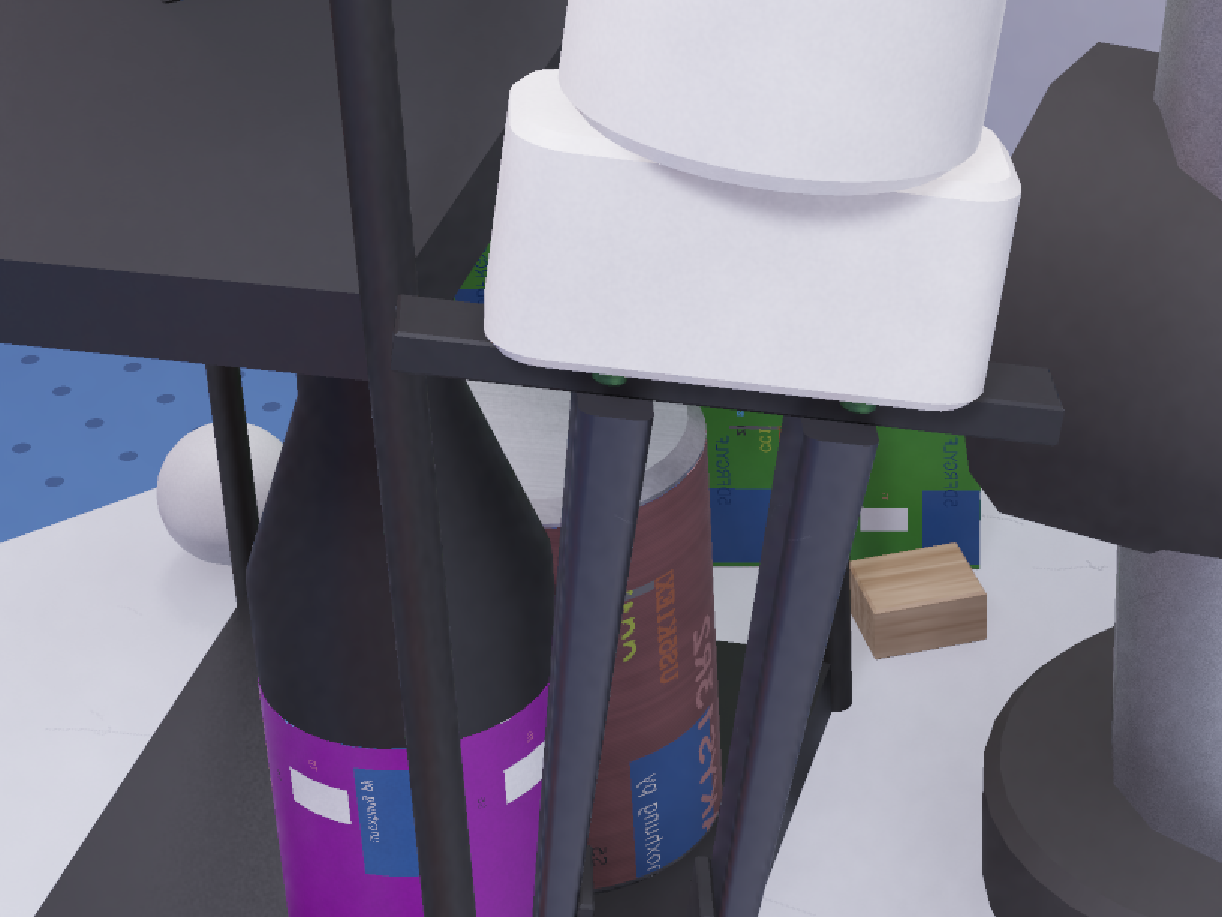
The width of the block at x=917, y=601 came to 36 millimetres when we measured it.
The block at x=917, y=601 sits 901 millimetres from the camera.
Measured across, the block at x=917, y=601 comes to 36 millimetres.
